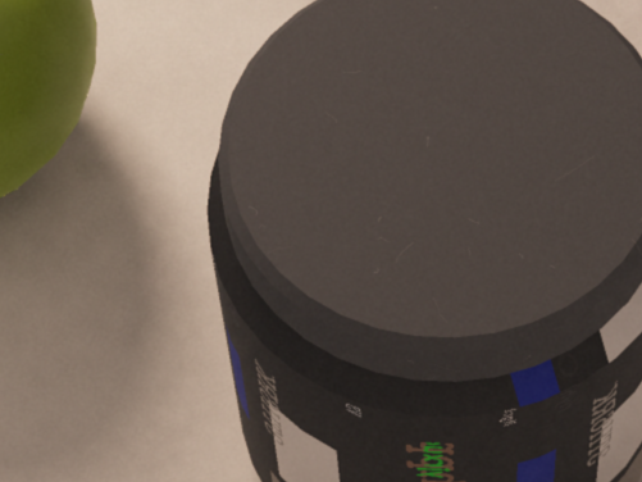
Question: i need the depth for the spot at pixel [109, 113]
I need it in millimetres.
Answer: 596

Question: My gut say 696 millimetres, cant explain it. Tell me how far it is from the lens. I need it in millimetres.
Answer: 596

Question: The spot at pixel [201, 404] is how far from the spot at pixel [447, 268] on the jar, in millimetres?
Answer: 121

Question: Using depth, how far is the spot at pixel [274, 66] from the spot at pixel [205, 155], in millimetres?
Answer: 118

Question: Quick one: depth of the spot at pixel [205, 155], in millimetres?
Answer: 589

